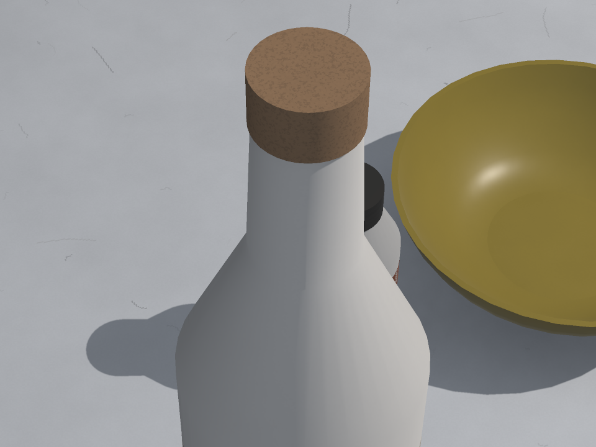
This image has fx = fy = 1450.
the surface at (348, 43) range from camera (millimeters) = 351
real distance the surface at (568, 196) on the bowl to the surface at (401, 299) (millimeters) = 324
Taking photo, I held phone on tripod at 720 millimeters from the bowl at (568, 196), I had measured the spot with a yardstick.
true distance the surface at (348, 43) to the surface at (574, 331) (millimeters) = 303
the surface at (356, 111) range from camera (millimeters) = 341
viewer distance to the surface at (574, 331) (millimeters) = 619
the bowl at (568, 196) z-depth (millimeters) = 720
